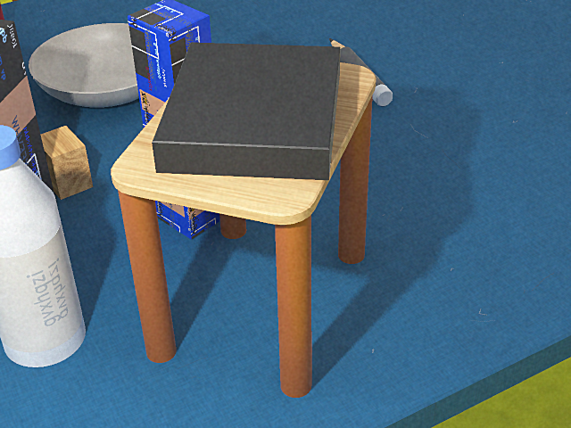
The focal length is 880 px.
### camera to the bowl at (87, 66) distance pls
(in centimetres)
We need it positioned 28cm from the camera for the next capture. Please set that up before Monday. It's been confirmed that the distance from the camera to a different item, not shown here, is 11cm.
91.7 cm

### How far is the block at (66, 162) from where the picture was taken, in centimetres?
73.4 cm

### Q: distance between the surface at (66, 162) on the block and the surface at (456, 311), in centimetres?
34.1 cm

